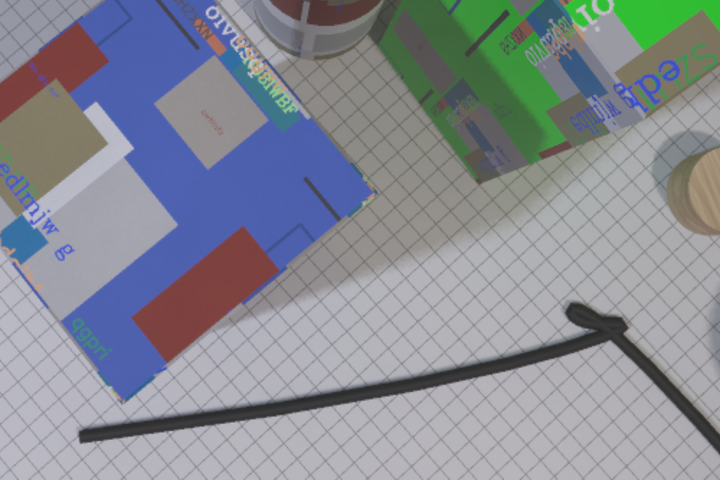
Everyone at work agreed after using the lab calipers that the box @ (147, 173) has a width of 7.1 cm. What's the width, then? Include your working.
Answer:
Real size = 7.1 cm (as stated)
There's nothing to calculate: the width is 7.1 cm.
